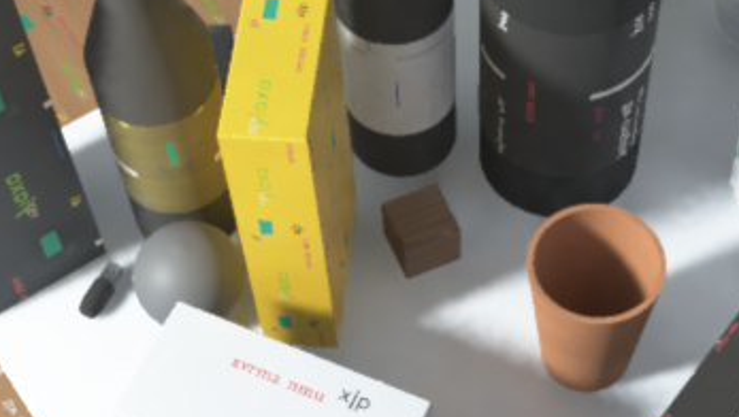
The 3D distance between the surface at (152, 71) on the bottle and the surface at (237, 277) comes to 5 inches.
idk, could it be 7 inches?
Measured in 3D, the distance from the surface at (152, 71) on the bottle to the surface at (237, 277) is 5 inches.
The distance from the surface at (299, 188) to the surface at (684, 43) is 12 inches.
